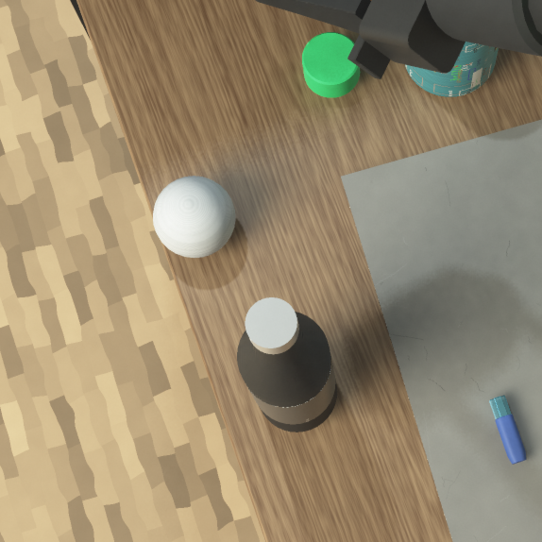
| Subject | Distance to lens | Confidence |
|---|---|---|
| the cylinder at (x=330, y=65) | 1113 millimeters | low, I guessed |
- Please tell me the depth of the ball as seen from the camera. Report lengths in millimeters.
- about 932 millimeters
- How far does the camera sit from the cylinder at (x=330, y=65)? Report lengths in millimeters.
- about 995 millimeters
